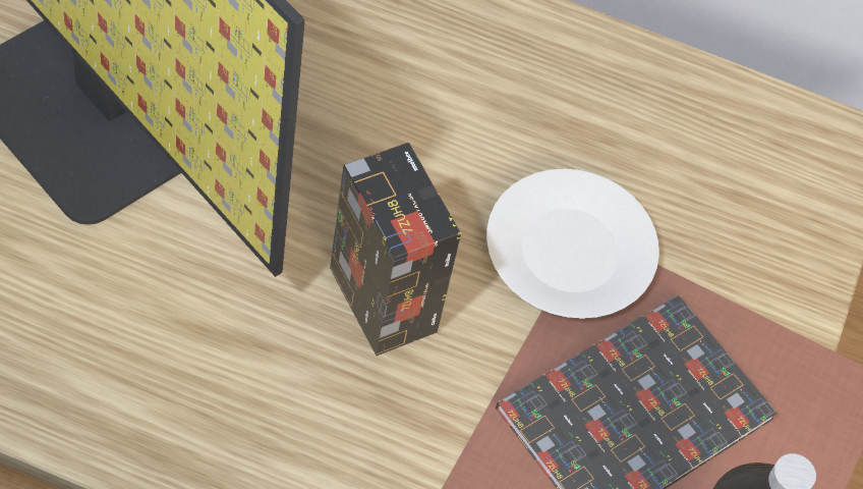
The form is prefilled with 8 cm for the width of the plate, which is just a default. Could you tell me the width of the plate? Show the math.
Distance ≈ 174.9 cm
Edge pixels: (487, 243), (657, 243)
Span in the image = 657 - 487 = 170 px
Focal length ≈ 1860 px
True span = distance * span in the image / focal length = 174.9 * 170 / 1860 = 16.0 cm
